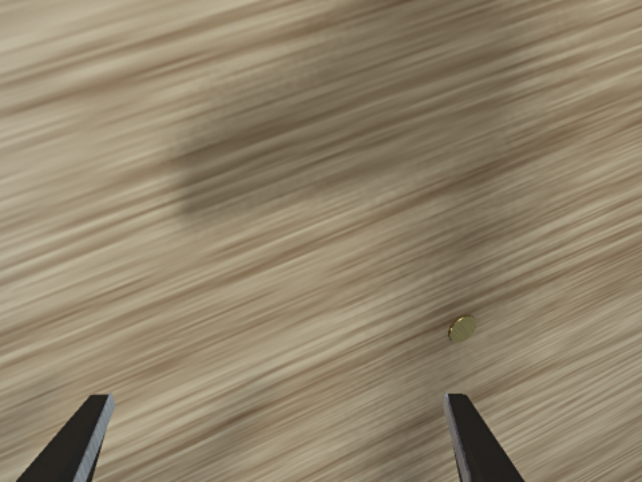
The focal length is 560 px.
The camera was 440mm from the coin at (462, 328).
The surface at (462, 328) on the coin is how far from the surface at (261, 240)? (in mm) 193mm
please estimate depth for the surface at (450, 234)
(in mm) 391mm
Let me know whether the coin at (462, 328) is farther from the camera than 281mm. yes
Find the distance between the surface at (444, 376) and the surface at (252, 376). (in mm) 172mm
